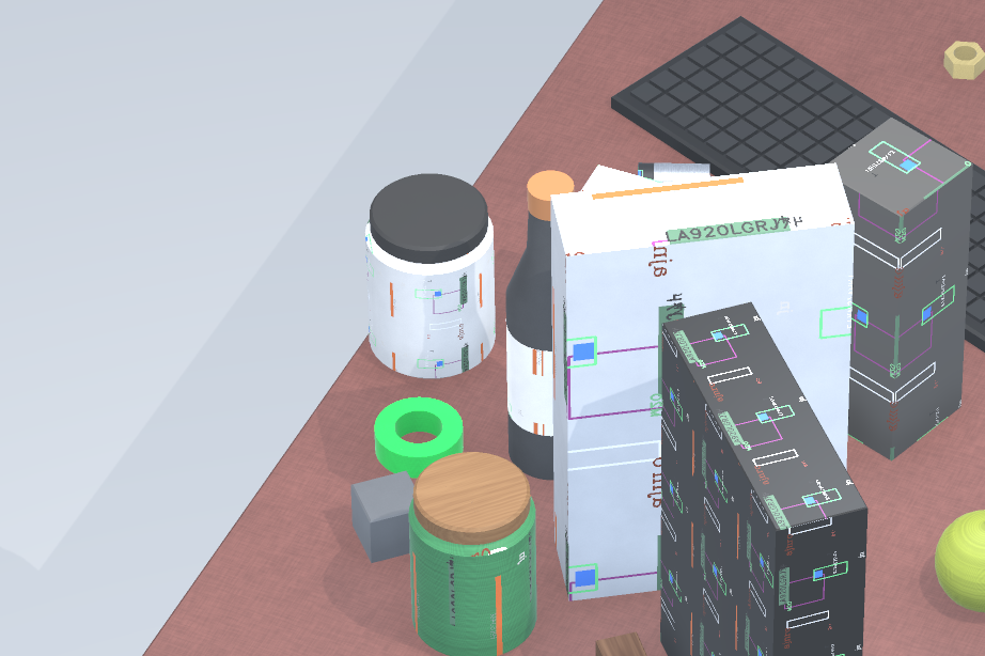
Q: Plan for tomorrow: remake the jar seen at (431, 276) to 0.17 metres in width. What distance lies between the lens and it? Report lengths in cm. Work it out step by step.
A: Actual size: about 8.5 cm
Endpoints: (366, 278), (493, 274)
Apparent size = sqrt((493 - 366)^2 + (278 - 274)^2) = 127 px
Focal length: about 6240 px
Distance from the camera = focal length * actual size / apparent size = 6240 * 8.5 / 127 = 417.6 cm
